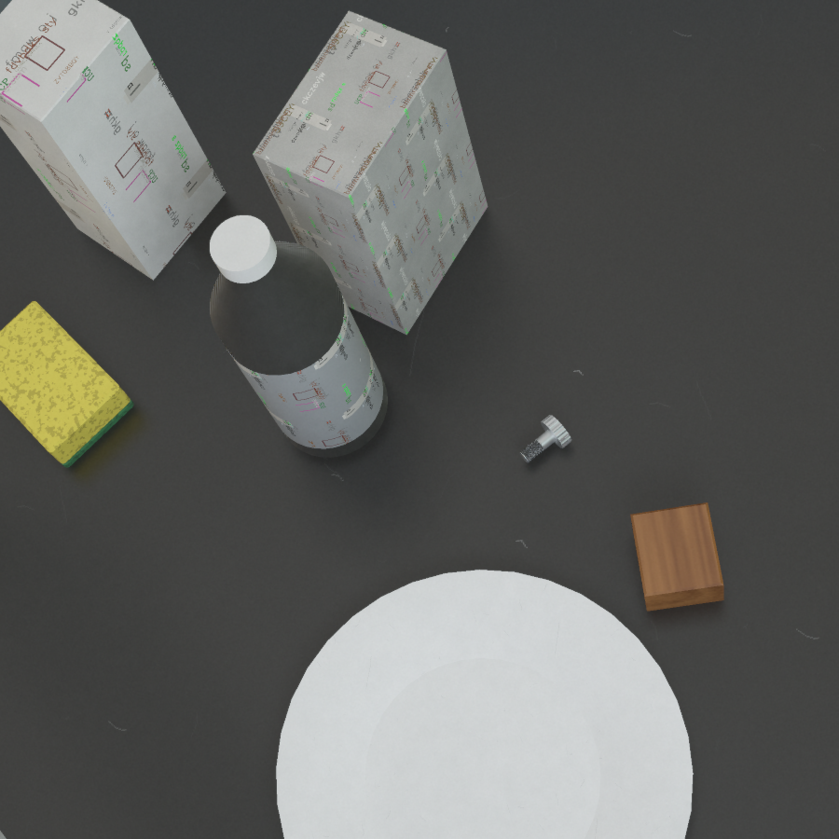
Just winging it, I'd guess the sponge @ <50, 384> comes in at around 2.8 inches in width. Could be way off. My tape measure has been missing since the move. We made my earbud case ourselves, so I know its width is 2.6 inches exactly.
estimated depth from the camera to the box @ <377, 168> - 32.7 inches
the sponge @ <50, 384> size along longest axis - 3.6 inches
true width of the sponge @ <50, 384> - 2.2 inches
